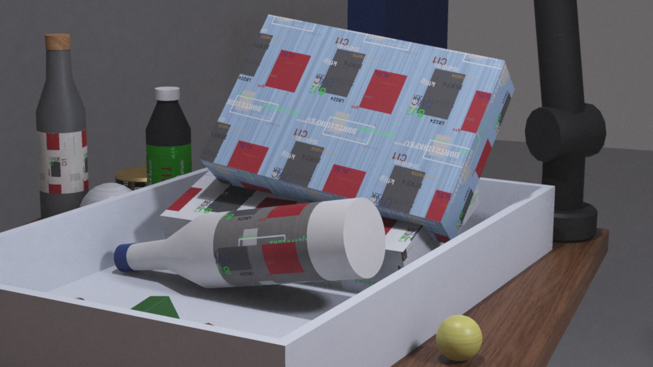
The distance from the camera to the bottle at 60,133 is 149 cm.
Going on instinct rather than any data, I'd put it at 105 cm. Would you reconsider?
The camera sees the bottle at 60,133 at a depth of 149 cm.
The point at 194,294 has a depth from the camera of 124 cm.
